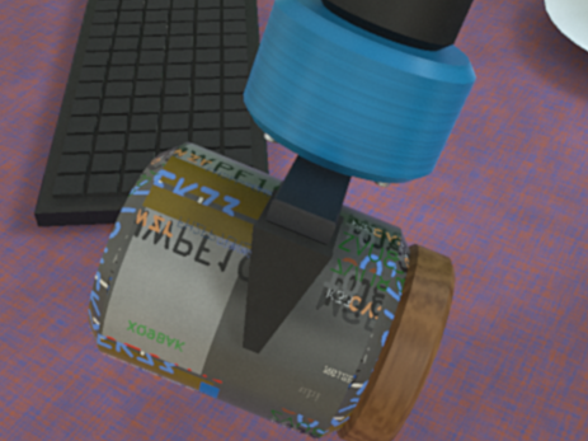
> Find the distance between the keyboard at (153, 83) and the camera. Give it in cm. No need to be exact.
about 52 cm
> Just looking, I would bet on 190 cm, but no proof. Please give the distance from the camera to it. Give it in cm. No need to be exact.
about 52 cm
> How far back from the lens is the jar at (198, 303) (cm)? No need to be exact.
about 22 cm
